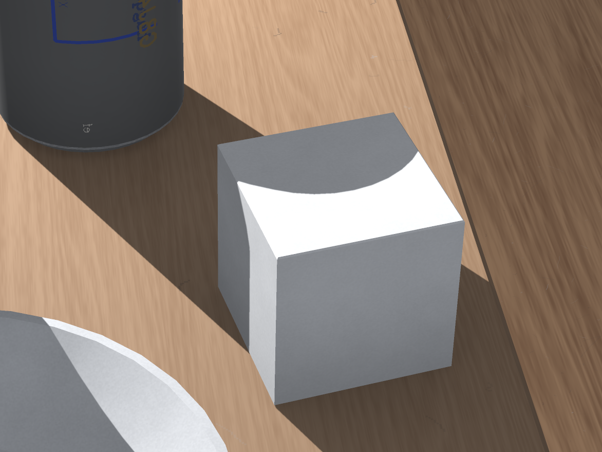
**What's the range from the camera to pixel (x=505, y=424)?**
57.4 centimeters

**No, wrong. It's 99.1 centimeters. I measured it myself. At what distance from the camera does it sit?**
99.1 centimeters

